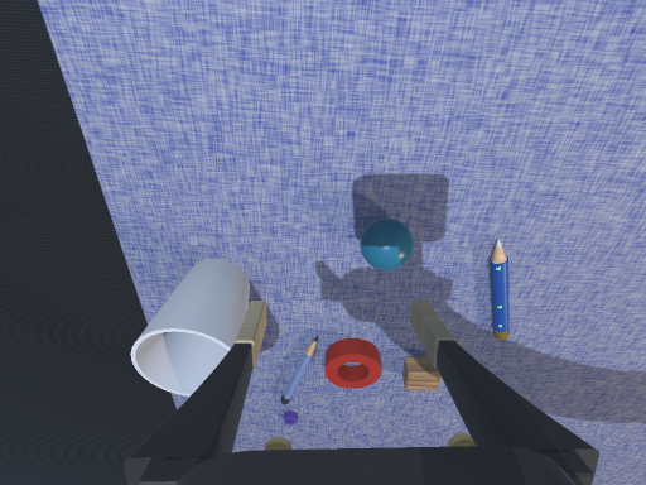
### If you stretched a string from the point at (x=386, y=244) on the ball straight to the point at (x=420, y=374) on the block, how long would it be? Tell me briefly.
Around 17.7 cm, point to point.

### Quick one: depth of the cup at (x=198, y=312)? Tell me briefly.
About 24.7 cm from the camera.

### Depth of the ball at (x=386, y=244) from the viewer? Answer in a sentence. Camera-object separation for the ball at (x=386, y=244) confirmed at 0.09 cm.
I think there's been a mix-up: it looks like 25.2 cm, not 0.09 cm.

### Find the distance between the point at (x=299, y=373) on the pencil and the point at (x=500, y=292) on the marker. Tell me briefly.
About 21.1 cm.

